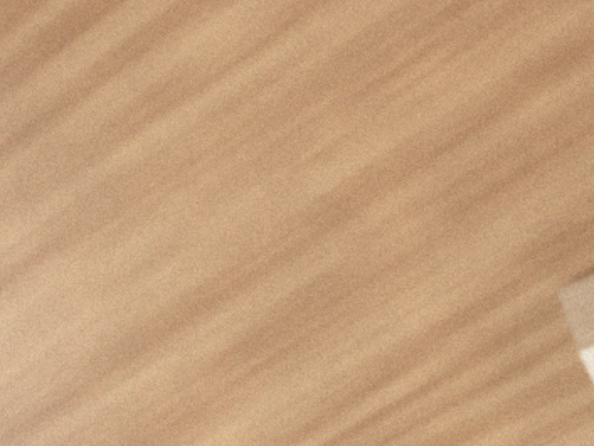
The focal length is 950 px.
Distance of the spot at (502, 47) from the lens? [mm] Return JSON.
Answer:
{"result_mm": 233}
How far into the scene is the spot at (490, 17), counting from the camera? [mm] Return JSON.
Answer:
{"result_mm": 230}
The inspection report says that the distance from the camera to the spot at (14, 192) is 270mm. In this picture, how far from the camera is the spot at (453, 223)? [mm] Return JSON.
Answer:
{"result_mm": 267}
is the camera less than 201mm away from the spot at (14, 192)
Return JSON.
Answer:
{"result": false}
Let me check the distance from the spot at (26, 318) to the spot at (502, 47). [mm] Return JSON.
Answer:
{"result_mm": 159}
